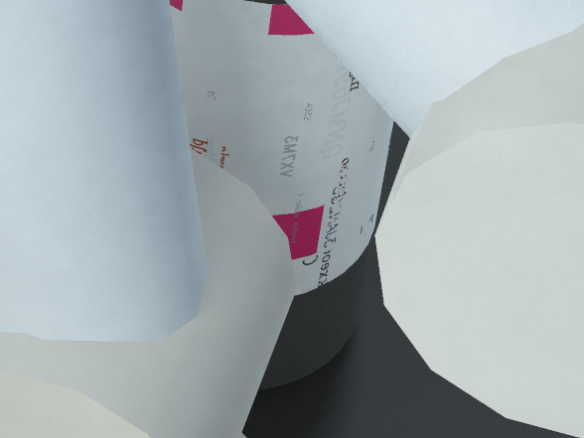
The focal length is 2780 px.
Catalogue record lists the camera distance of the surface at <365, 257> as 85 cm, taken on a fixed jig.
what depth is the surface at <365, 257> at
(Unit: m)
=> 0.85
